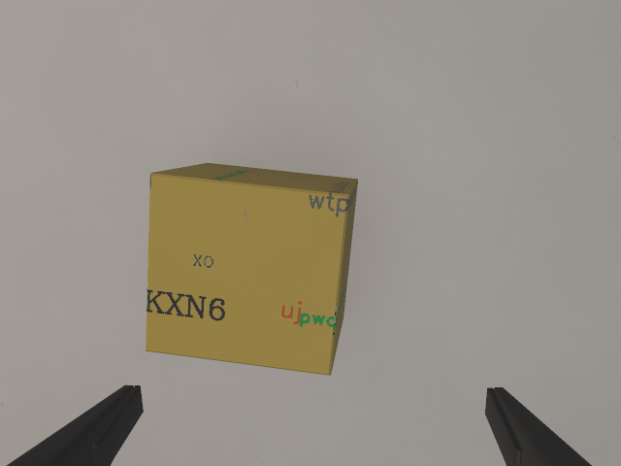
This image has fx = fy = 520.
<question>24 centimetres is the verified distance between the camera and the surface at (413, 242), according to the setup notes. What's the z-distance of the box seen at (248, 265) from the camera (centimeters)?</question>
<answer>That's 18.8cm.</answer>
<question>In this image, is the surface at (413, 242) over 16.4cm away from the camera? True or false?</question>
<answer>True</answer>
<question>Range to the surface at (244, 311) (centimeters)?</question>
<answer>It's 19.1cm away.</answer>
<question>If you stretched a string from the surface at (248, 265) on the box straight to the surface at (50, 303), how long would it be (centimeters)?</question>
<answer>I get 14.1cm.</answer>
